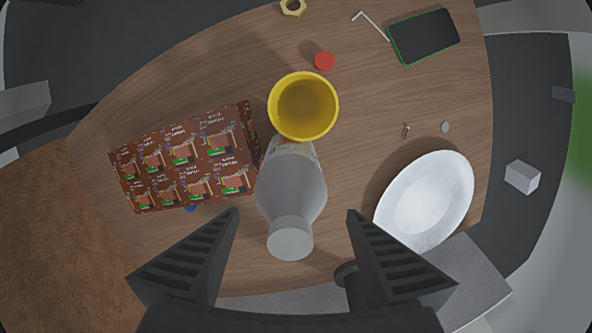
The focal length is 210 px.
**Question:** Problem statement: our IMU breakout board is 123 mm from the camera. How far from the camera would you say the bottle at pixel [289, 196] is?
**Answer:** The camera is 148 mm from the bottle at pixel [289, 196].

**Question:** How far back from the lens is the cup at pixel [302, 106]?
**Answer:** Maybe 288 mm.

